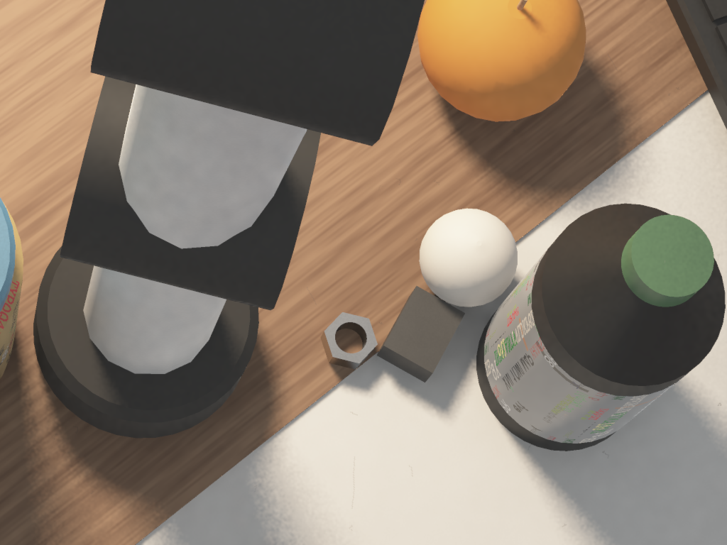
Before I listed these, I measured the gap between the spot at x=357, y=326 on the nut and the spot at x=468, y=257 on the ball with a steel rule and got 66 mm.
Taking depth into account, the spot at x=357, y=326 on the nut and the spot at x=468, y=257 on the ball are 66 mm apart.
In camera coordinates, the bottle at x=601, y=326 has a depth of 1060 mm.
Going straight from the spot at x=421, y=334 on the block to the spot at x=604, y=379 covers 136 mm.
